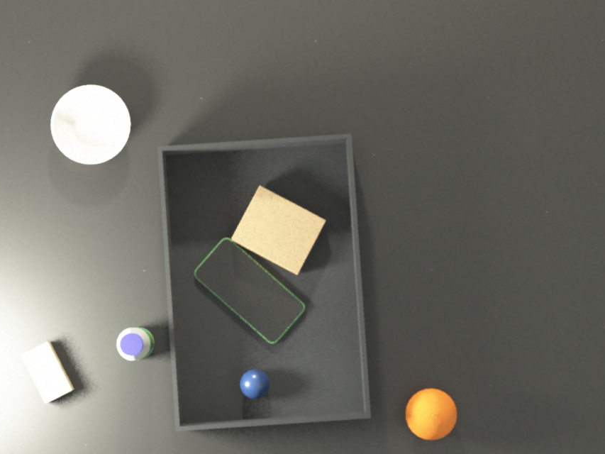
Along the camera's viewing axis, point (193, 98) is 2.78 m out.
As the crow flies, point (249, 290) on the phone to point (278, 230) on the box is 0.09 m.
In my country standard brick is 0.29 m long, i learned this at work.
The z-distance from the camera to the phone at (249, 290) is 2.76 m.
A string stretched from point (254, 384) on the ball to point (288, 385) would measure 0.06 m.
